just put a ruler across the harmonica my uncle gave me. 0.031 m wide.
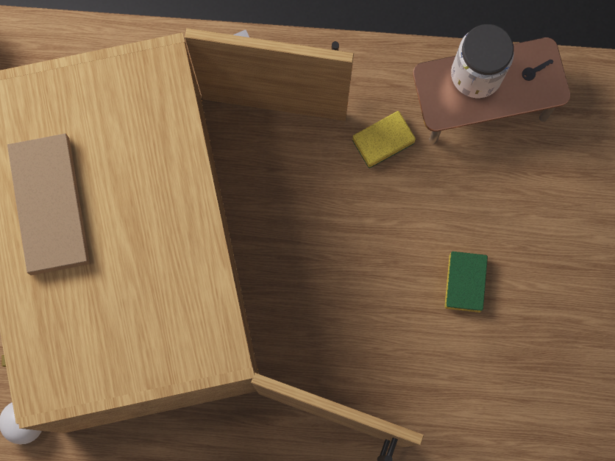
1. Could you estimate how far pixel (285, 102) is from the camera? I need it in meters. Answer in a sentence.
The depth is 1.82 m.
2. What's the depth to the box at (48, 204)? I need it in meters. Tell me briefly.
About 1.52 m from the camera.
